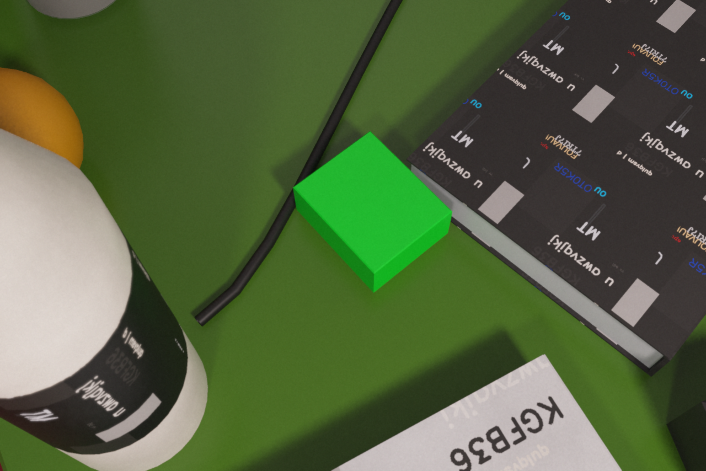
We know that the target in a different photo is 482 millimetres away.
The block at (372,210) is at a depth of 326 millimetres.
